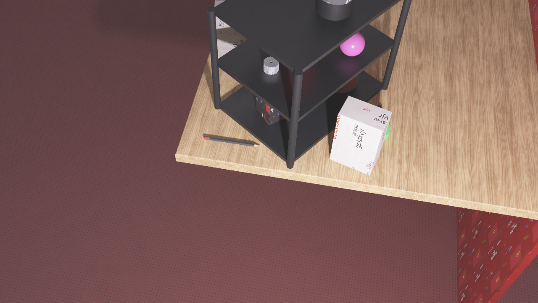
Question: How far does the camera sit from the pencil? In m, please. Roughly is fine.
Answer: Around 1.4 m.

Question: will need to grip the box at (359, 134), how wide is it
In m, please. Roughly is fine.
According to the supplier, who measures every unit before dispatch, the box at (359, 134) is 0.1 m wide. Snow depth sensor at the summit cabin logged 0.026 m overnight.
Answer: 0.1 m.

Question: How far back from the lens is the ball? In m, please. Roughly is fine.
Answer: Around 1.2 m.

